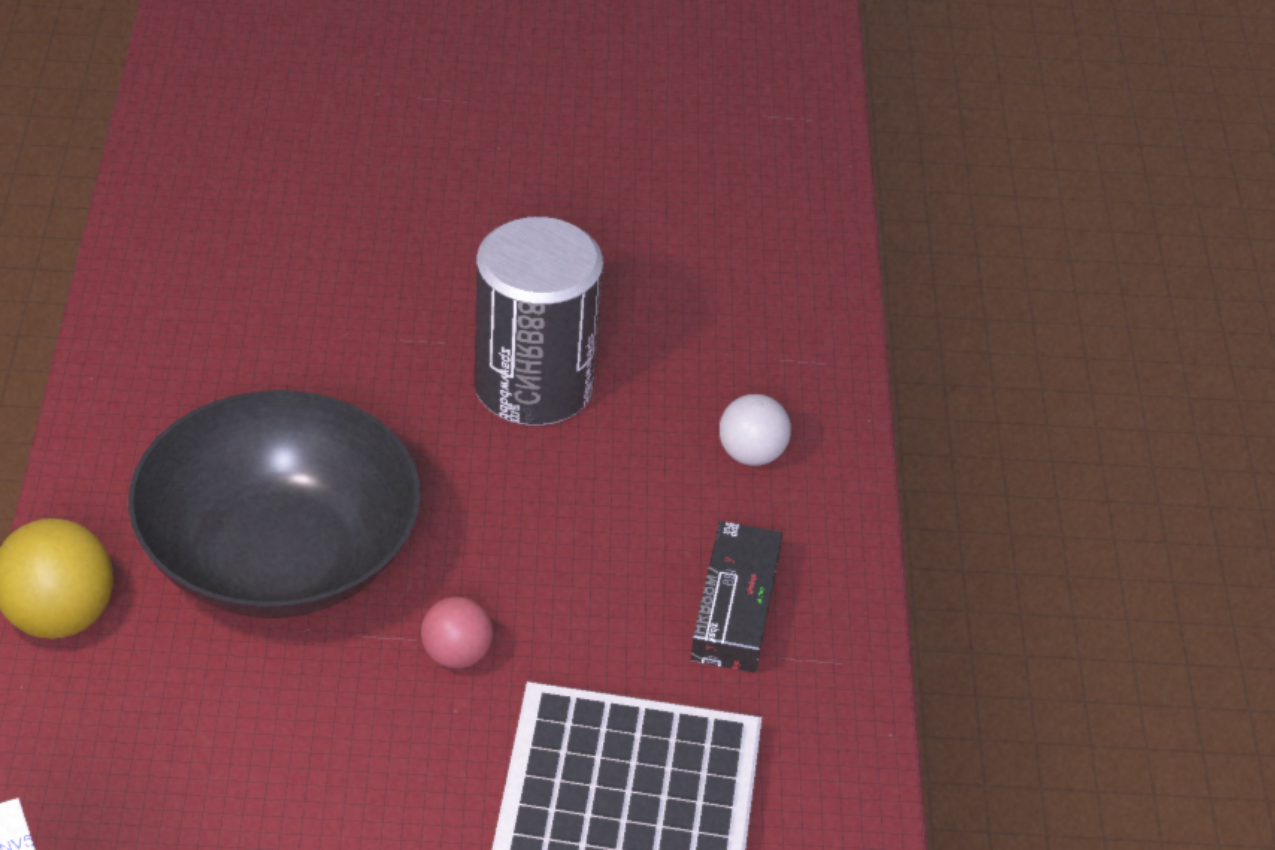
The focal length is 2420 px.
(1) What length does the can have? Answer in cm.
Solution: About 13 cm.
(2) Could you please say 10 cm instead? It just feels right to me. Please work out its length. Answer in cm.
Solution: Roughly 13 cm.
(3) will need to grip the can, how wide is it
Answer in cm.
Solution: It measures about 7 cm.
